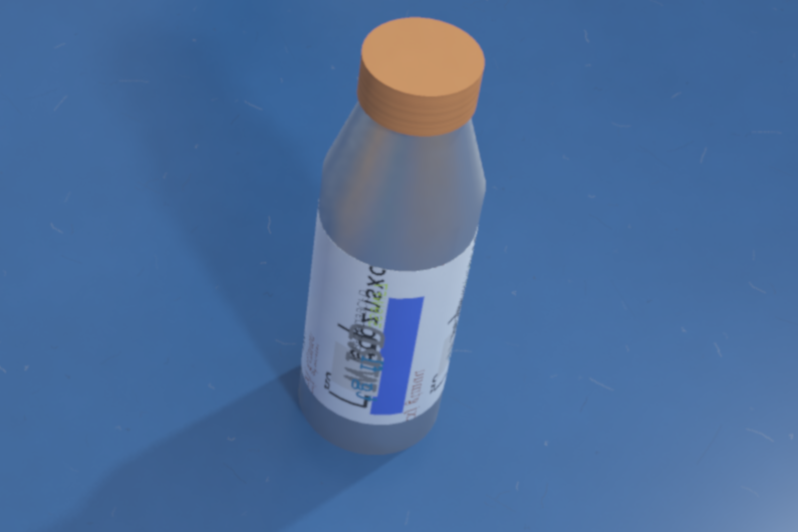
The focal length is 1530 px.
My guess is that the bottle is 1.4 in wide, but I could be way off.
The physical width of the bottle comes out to 1.6 in.
